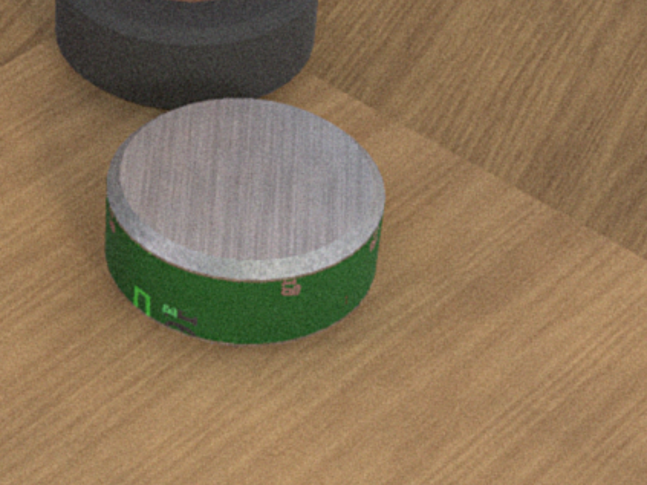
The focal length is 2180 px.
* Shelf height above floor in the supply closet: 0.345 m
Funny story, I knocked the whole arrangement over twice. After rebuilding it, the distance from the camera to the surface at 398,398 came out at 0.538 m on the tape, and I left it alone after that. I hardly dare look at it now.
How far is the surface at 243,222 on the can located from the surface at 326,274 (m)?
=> about 0.024 m
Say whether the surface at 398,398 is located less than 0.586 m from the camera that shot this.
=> yes
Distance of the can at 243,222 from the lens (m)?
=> about 0.538 m
